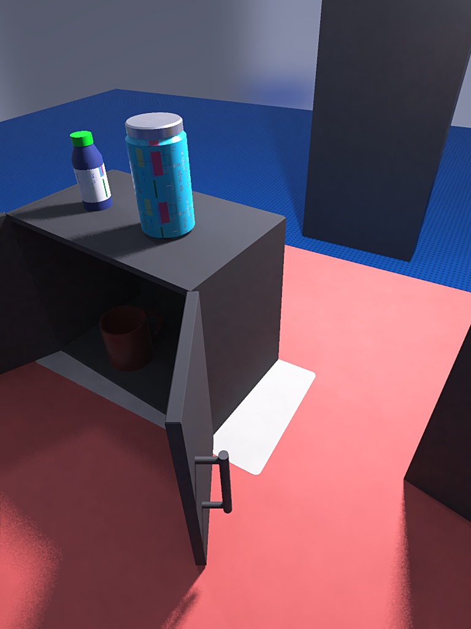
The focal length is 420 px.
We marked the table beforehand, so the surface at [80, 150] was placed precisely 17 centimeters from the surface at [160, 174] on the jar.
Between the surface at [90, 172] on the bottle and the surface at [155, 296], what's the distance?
About 36.9 centimeters.
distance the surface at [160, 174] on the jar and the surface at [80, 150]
17 centimeters.
